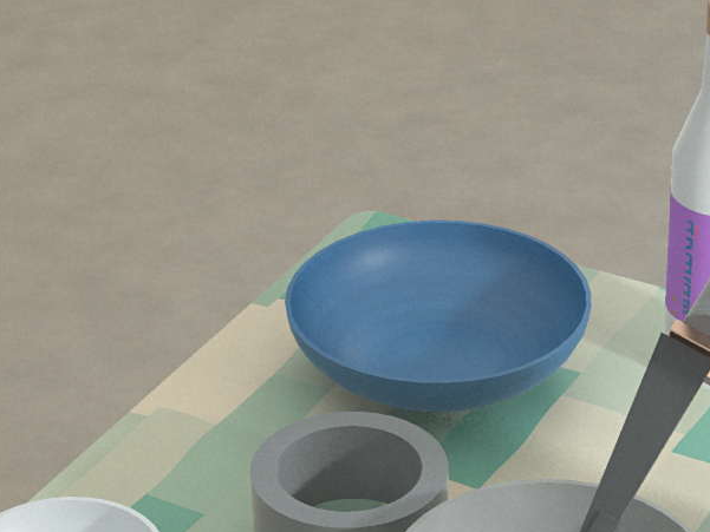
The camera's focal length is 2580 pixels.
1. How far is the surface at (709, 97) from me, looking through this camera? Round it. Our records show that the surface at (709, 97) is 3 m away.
It's 3 m, as stated.
